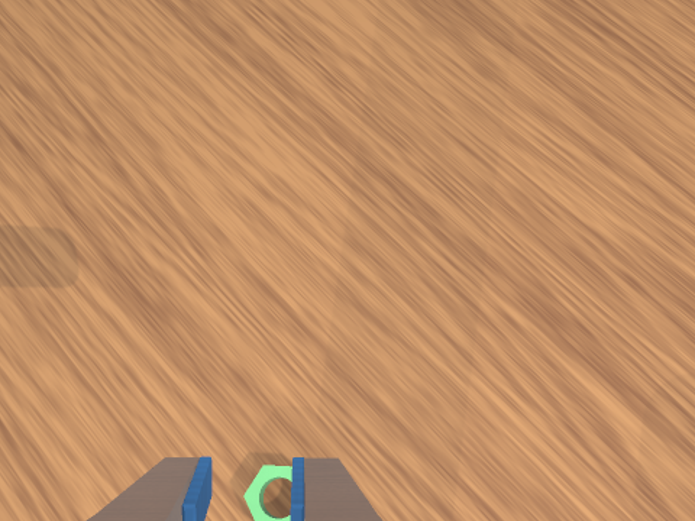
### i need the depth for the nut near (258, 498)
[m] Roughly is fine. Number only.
0.38

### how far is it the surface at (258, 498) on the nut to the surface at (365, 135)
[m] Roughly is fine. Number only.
0.28

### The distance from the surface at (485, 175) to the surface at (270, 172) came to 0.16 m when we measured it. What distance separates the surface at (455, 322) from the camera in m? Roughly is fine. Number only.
0.43

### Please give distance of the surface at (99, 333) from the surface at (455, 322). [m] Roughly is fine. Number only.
0.25

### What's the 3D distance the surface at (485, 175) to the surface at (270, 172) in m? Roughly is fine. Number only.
0.16

